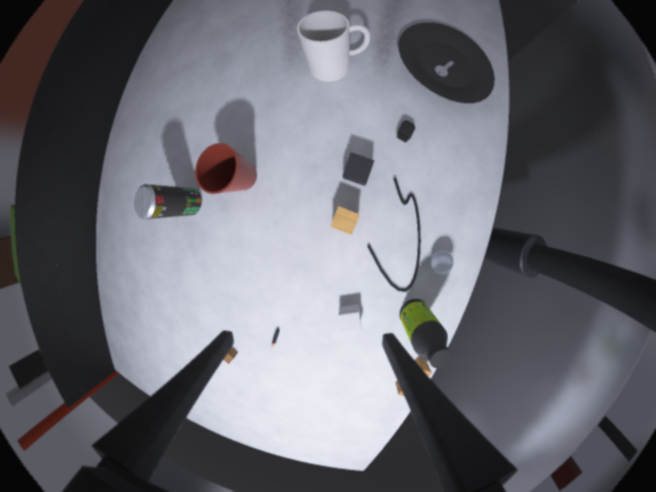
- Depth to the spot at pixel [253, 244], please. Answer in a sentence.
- I'd say 39.7cm.
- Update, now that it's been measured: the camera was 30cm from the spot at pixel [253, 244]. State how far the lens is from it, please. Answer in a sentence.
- The answer is 30cm.
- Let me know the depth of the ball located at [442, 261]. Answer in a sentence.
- It's 25.4cm away.
